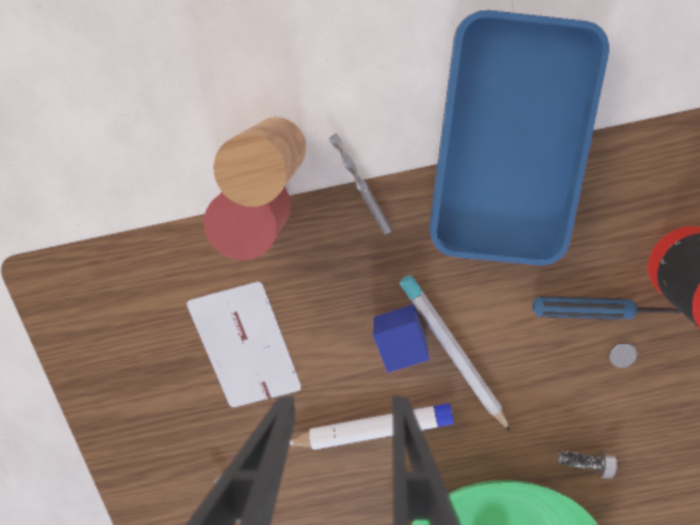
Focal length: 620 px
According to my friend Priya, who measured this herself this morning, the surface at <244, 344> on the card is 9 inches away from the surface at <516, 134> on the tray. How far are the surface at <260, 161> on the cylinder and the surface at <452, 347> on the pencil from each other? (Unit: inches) 7.4
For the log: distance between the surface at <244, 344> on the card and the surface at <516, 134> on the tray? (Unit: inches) 9
